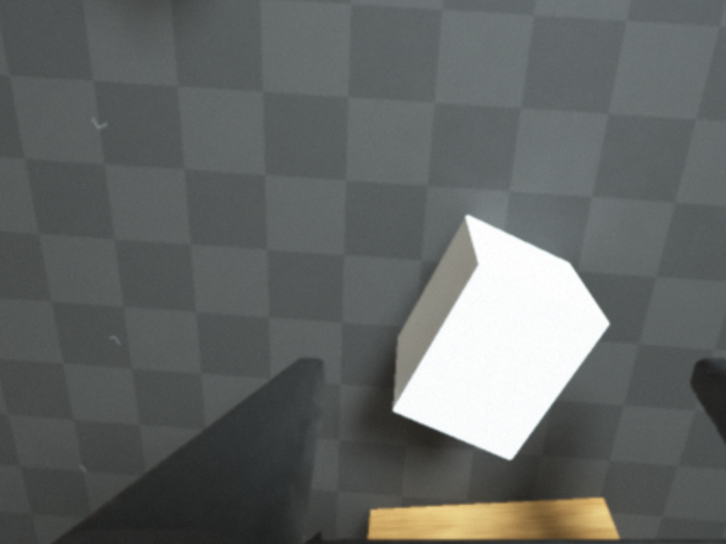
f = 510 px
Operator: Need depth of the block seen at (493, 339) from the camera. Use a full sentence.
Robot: Seen from the camera, the block seen at (493, 339) lies at a depth of 4.7 inches.
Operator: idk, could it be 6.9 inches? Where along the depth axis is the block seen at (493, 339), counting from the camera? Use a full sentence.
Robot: The distance between the lens and the block seen at (493, 339) is 4.7 inches.
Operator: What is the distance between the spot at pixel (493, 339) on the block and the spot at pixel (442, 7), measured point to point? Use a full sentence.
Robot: Between the spot at pixel (493, 339) on the block and the spot at pixel (442, 7), the distance is 3.2 inches.
